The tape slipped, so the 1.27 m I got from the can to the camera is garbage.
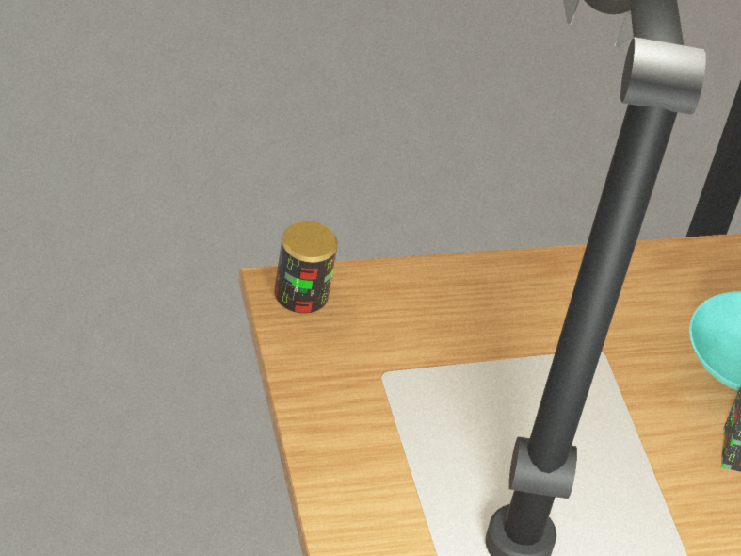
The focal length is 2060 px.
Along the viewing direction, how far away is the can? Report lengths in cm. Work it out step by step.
True size ~ 7.3 cm
Edge pixels: (278, 263), (333, 271)
Size in pixels = sqrt((333 - 278)**2 + (271 - 263)**2) = 56 px
Distance from the camera = focal length * true size / size in pixels = 2060 * 7.3 / 56 = 268.5 cm
